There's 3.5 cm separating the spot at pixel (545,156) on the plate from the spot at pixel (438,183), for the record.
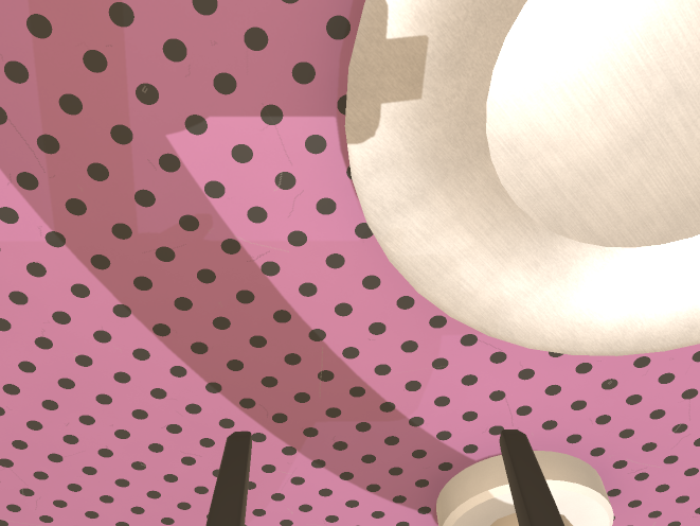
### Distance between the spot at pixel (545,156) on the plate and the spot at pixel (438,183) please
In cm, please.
3.5 cm

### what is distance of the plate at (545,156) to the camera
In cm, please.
21.6 cm

